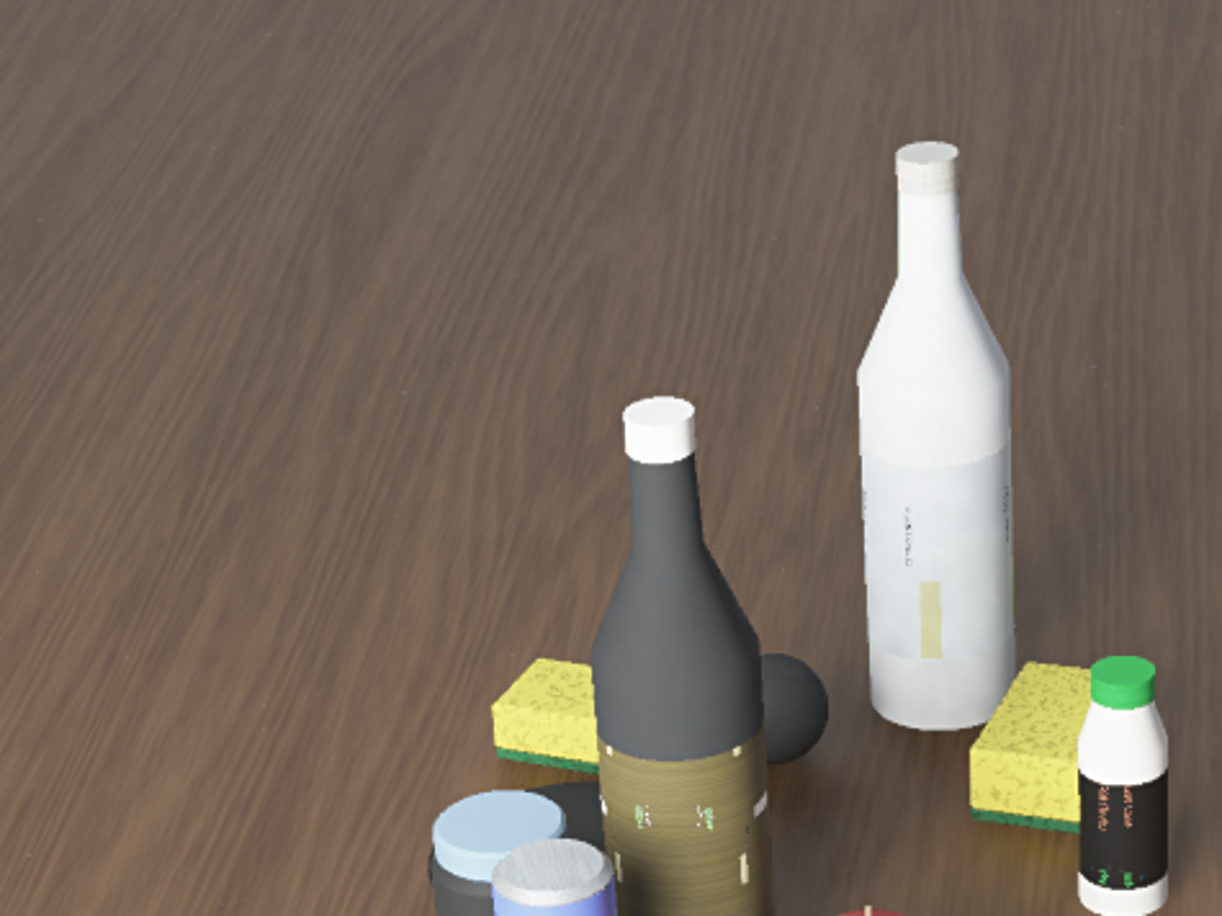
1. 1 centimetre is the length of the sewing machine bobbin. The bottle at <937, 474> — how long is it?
31 centimetres
